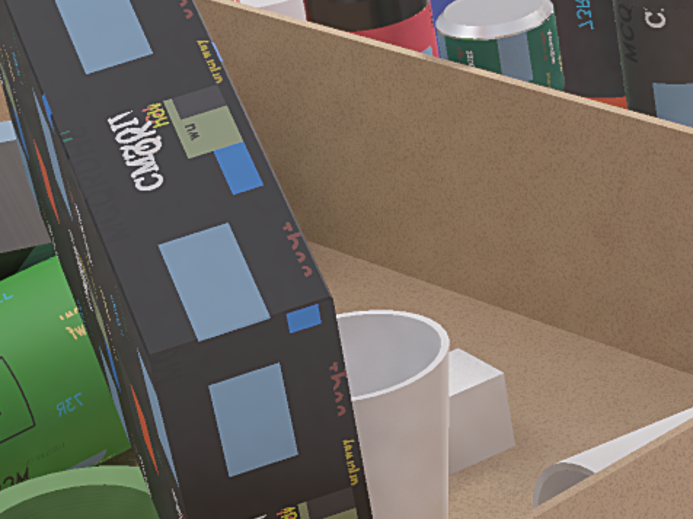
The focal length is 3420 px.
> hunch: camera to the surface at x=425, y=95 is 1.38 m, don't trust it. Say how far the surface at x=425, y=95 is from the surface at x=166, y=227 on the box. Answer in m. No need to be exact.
0.46
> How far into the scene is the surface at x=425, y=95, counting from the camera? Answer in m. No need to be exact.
1.53
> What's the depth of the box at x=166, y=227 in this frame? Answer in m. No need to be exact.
1.08
